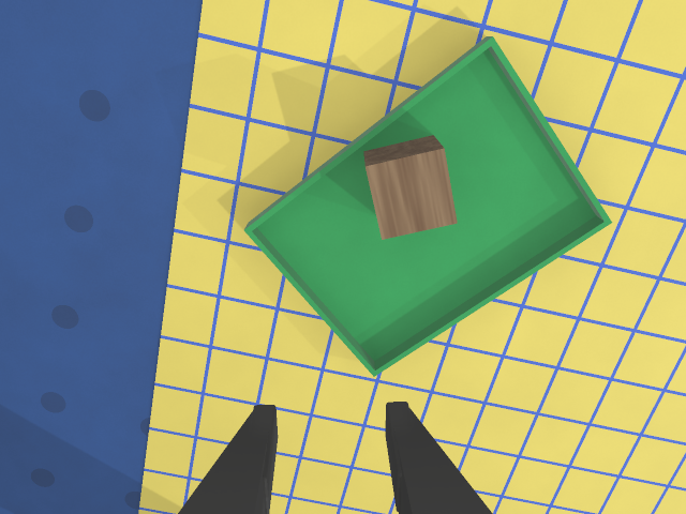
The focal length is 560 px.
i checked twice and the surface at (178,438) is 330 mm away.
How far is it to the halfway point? 165 mm
